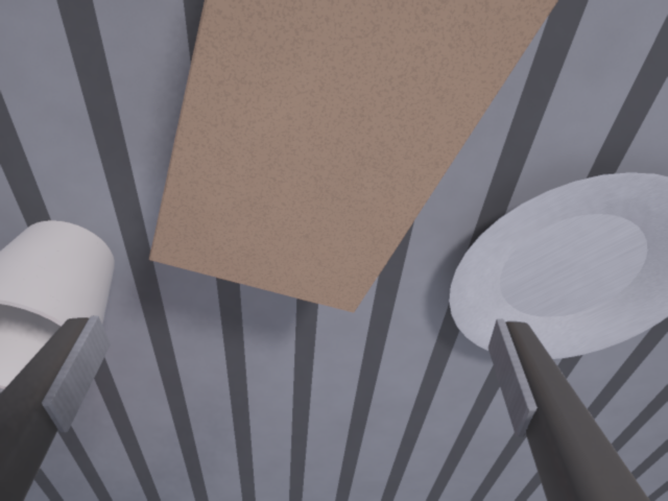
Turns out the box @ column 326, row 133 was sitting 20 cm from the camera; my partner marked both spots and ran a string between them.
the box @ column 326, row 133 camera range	20 cm
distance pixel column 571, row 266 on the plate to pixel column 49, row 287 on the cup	33 cm
